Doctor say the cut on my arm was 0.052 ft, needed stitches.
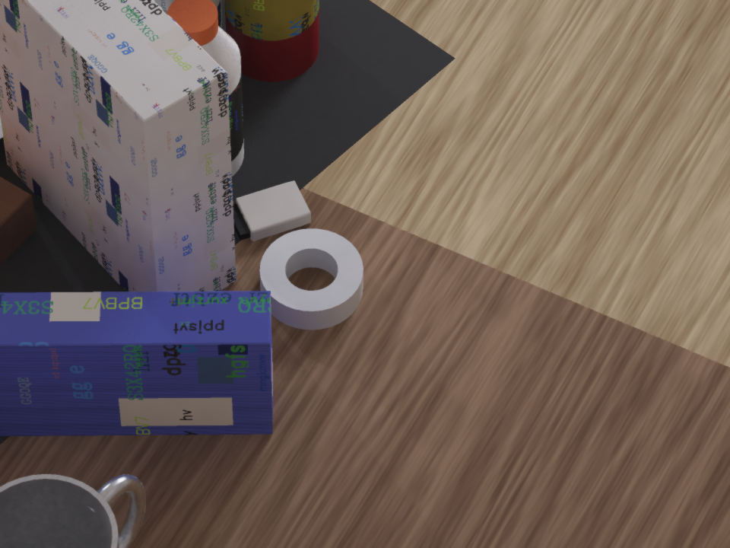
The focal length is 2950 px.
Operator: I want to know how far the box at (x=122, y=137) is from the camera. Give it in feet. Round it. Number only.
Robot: 5
